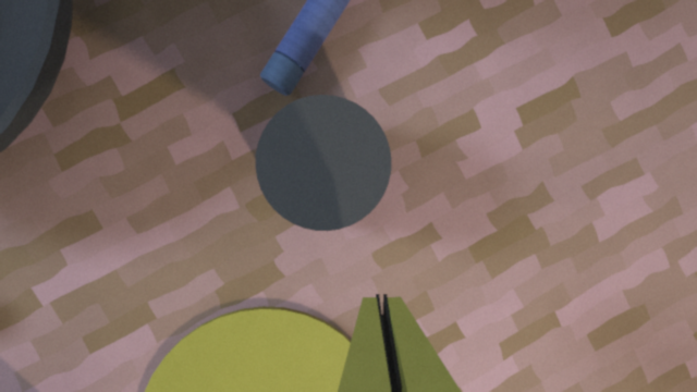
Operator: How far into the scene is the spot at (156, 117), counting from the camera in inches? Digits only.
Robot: 6.4
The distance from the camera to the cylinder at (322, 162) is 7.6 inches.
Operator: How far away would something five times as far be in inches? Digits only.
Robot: 38
